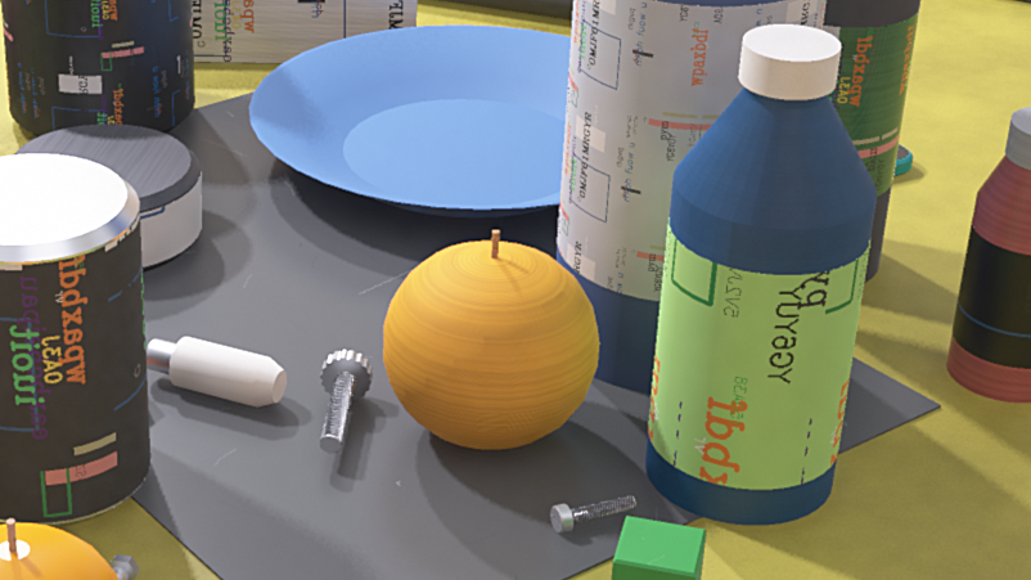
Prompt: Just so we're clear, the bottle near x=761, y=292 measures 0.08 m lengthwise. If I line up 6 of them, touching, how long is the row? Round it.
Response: It works out to 0.48 m.

